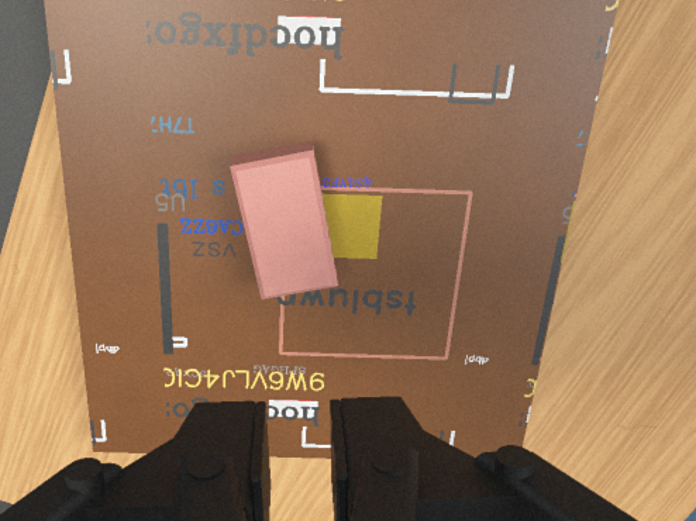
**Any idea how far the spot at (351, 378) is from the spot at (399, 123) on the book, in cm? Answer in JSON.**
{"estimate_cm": 9.1}

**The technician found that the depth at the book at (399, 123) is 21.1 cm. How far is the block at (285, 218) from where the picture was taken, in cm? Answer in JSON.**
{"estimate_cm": 20.4}

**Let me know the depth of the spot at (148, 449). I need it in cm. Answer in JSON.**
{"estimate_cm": 24.9}

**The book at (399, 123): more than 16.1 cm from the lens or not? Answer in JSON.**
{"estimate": true}

